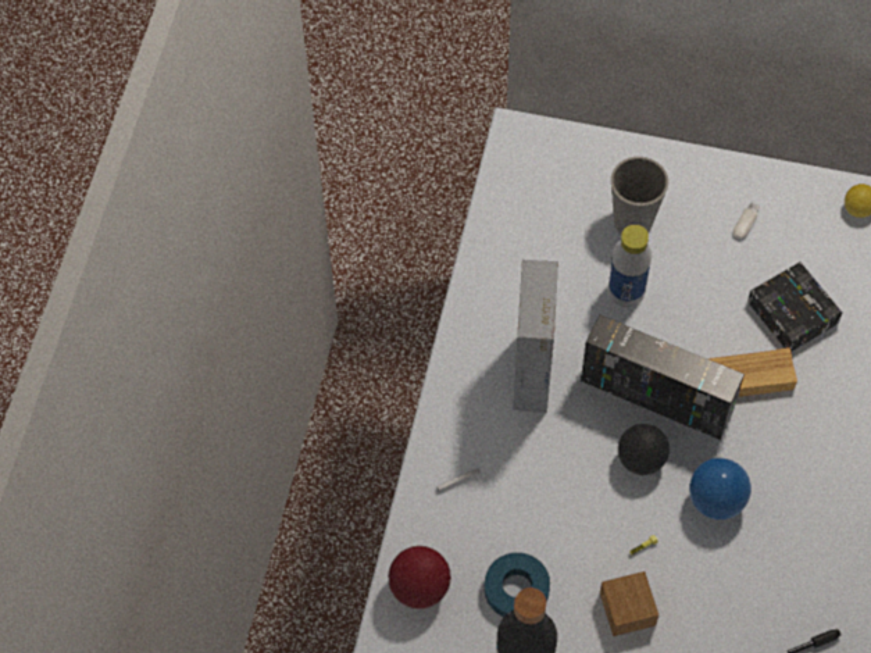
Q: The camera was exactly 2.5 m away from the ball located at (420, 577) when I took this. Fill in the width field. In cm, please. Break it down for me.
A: Distance from the camera = 250.0 cm (as stated)
Opposite edges: (397, 599), (440, 555)
Span in pixels = √((440 - 397)² + (599 - 555)²) = 62 px
Focal length ≈ 1890 px
Real span = distance from the camera × span in pixels / focal length = 250.0 × 62 / 1890 = 8.2 cm
